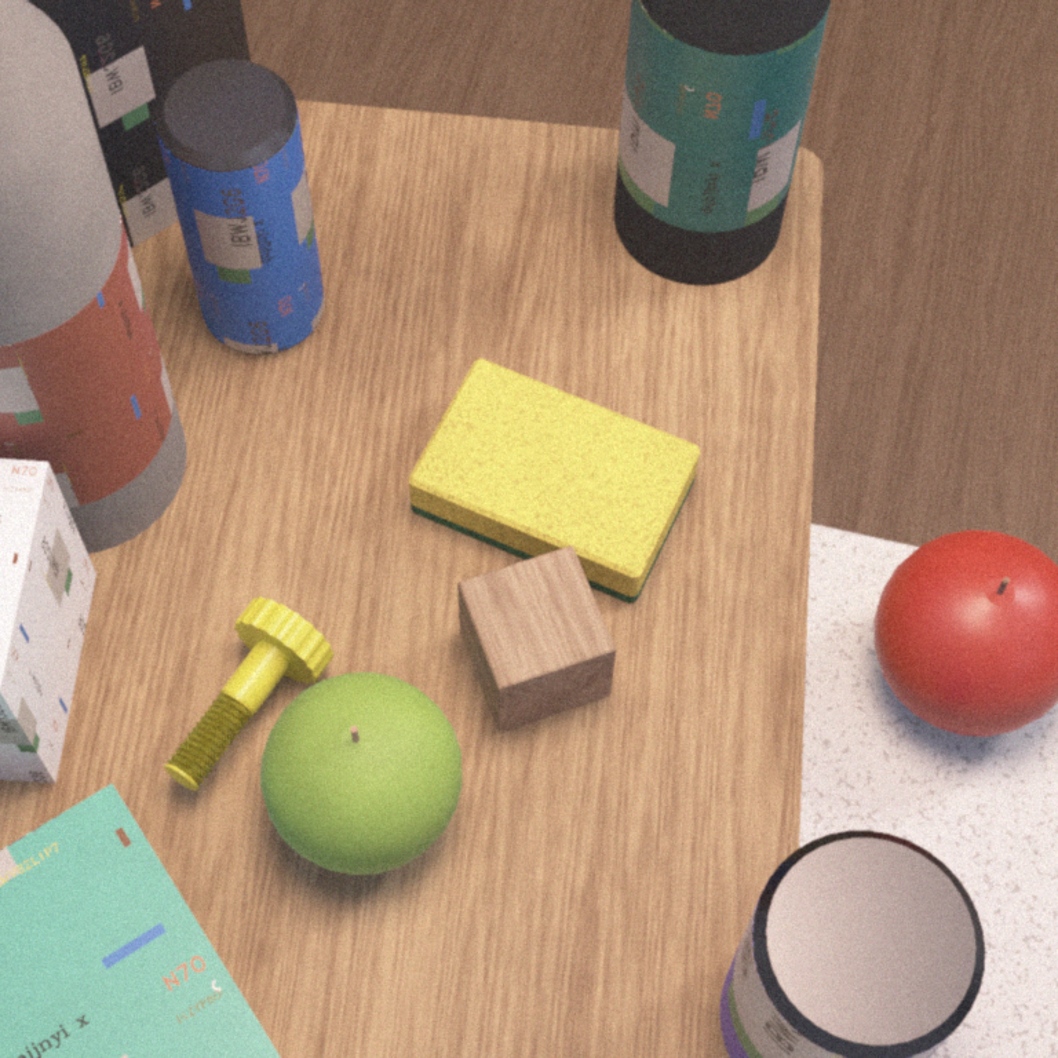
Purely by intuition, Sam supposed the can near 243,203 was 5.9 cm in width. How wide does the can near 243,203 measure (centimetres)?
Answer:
5.1
